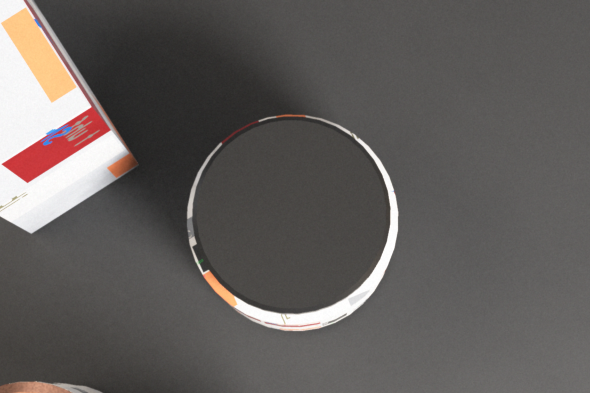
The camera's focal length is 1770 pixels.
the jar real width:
0.088 m
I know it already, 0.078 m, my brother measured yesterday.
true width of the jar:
0.078 m
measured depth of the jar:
0.645 m
